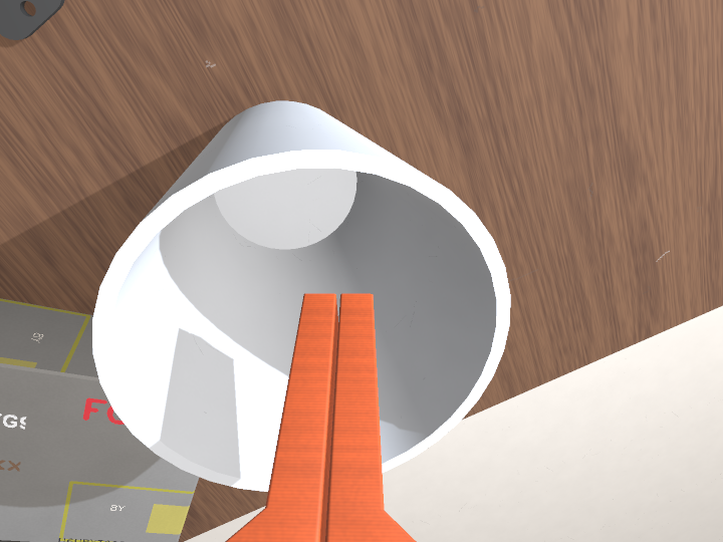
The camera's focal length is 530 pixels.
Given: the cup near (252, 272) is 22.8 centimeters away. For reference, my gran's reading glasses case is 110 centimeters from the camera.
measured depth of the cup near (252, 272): 22.8 centimeters.
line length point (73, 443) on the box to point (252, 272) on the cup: 11.1 centimeters.
